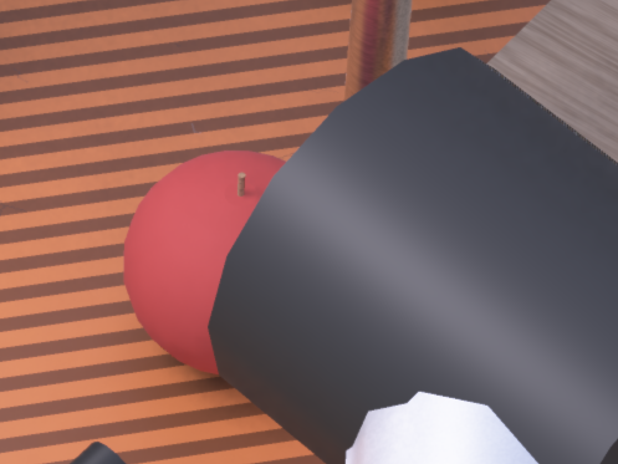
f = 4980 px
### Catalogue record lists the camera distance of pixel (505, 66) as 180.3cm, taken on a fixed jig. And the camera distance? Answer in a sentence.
The stated value is 180.3cm.

